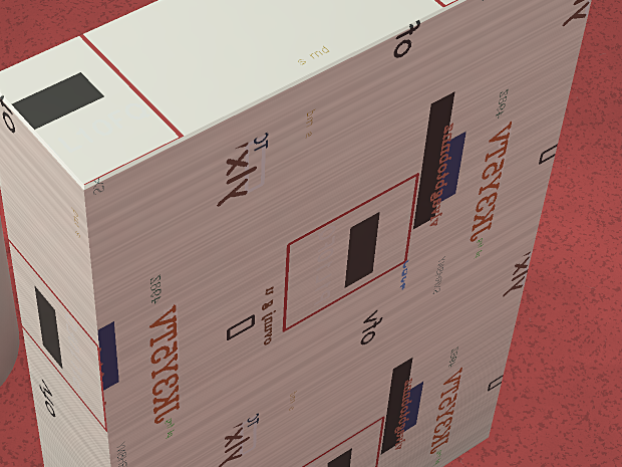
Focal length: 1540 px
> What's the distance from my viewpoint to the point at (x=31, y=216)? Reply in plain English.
The distance from the camera to the point at (x=31, y=216) is 18.2 in.
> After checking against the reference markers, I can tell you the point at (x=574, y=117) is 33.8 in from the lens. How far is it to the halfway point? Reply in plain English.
That would be 16.9 in.
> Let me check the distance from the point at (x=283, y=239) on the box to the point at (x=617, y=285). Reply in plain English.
As the crow flies, the point at (x=283, y=239) on the box to the point at (x=617, y=285) is 13 in.
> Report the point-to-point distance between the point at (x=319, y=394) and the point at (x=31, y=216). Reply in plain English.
As the crow flies, the point at (x=319, y=394) to the point at (x=31, y=216) is 6.2 in.
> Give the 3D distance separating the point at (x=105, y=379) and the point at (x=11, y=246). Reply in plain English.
The point at (x=105, y=379) and the point at (x=11, y=246) are 2.2 in apart.
